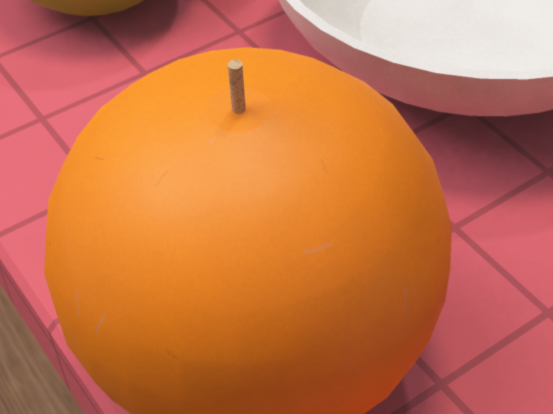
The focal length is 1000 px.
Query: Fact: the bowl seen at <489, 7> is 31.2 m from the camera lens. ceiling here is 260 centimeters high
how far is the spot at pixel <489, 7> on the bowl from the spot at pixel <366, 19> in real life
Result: 3.9 centimeters
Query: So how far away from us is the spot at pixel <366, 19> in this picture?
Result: 30.9 centimeters
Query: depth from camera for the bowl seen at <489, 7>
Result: That 31.2 m doesn't fit this picture. I'd estimate 31.2 centimeters.
